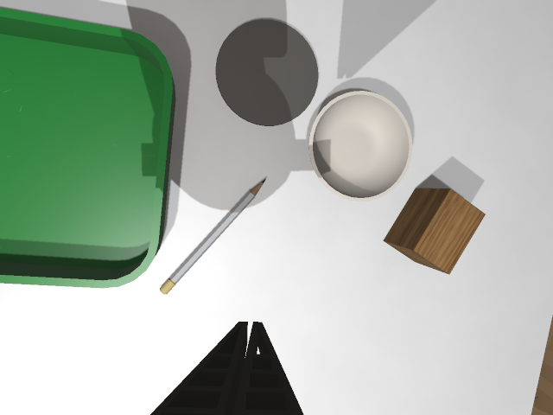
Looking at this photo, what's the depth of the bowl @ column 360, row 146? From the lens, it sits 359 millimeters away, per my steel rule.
359 millimeters.
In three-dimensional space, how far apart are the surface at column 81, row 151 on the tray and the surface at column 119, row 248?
Straight line: 82 millimeters.
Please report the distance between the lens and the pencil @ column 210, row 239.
Depth: 335 millimeters.
